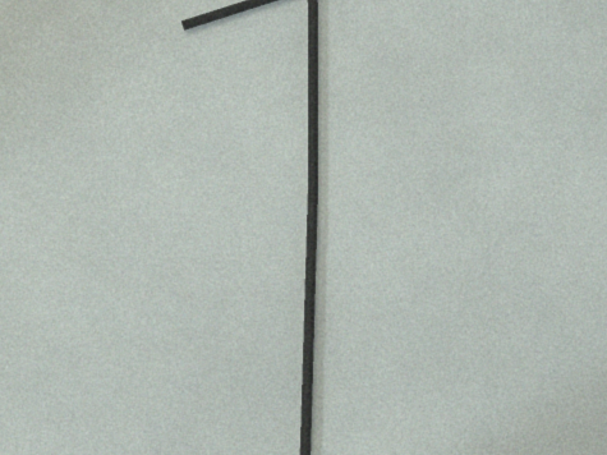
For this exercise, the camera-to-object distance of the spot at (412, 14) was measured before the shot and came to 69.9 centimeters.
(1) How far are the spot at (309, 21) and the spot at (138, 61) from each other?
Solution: 7 centimeters.
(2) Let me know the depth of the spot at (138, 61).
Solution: 68.8 centimeters.
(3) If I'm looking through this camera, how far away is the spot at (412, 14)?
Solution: 69.9 centimeters.
